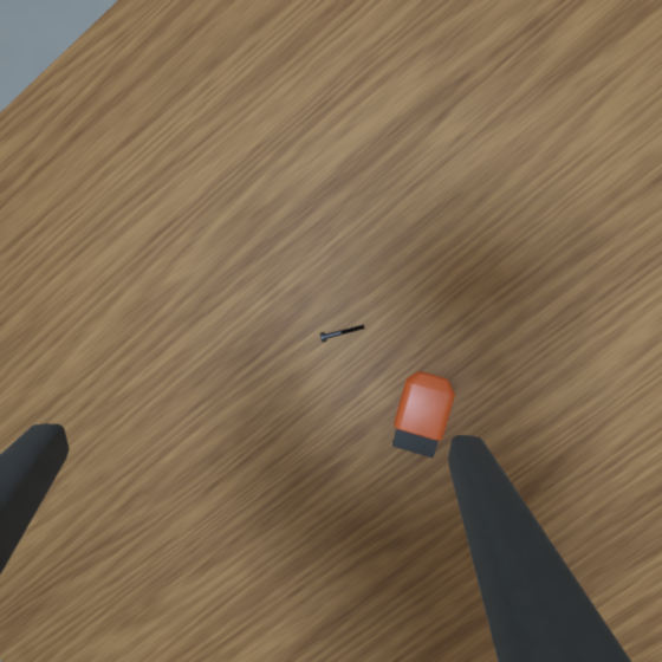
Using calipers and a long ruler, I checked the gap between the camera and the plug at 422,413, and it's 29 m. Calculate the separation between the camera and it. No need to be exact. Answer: It looks closer to 29 centimeters, so I'd double-check that 29 m.
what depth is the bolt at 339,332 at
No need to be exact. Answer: 31 centimeters
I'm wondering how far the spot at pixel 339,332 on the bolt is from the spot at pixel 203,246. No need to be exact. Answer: 9 centimeters
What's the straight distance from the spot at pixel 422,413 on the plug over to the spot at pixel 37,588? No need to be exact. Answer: 26 centimeters
